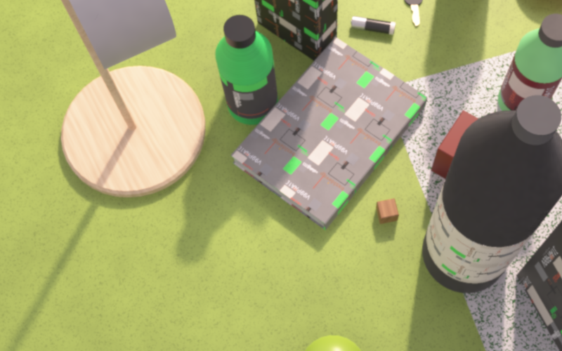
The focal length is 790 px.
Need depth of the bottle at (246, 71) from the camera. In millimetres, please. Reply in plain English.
It's about 776 mm away.

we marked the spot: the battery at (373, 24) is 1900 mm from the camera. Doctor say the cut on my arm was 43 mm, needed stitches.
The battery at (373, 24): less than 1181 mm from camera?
No

